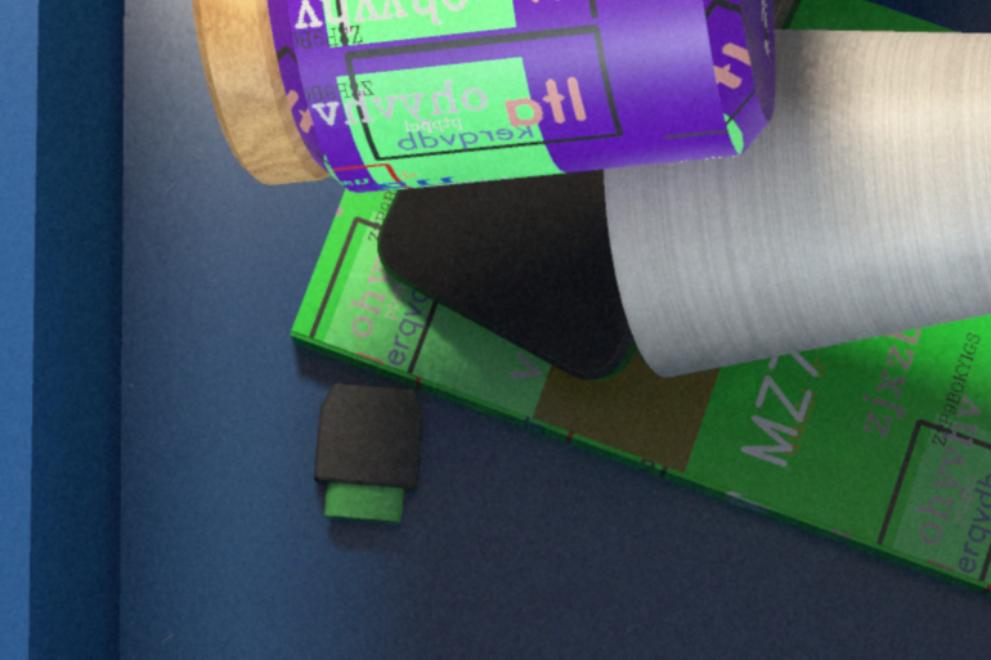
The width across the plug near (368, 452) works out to 0.025 m.
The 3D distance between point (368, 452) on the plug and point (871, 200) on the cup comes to 0.166 m.
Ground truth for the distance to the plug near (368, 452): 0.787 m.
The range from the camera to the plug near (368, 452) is 0.787 m.
